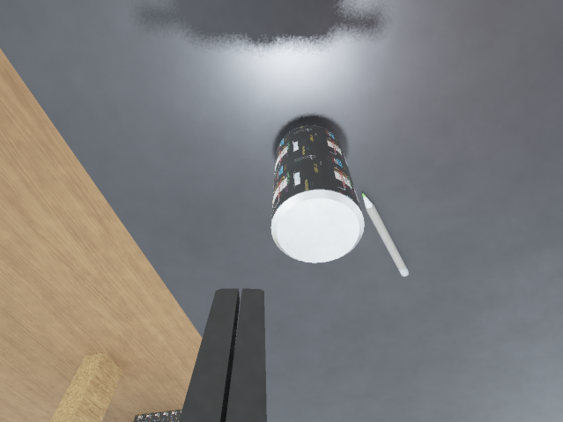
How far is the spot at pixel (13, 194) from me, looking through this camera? The depth of the spot at pixel (13, 194) is 1336mm.
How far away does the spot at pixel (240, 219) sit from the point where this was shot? Relative to the camera, the spot at pixel (240, 219) sits at a depth of 382mm.
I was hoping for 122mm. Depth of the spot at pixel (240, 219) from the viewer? The distance between the lens and the spot at pixel (240, 219) is 382mm.
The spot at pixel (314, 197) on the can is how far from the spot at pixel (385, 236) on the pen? Measured point to point, the spot at pixel (385, 236) on the pen and the spot at pixel (314, 197) on the can are 193mm apart.
